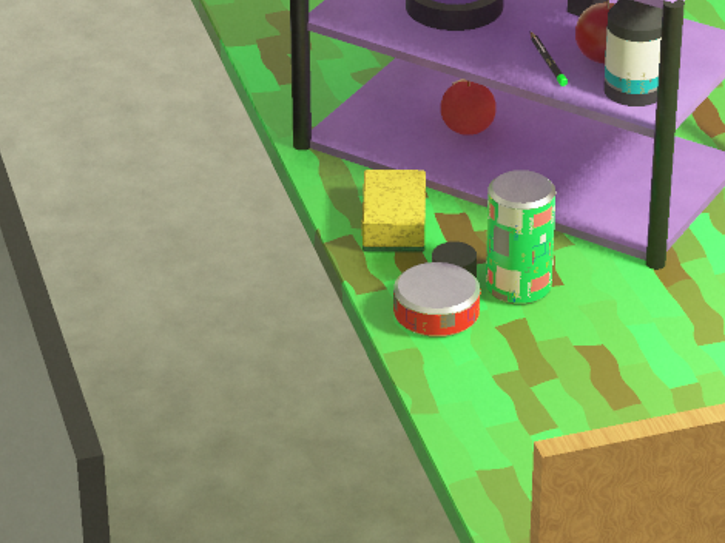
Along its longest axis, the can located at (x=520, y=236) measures 0.13 m.
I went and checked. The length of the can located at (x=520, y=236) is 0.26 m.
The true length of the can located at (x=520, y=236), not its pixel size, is 0.26 m.
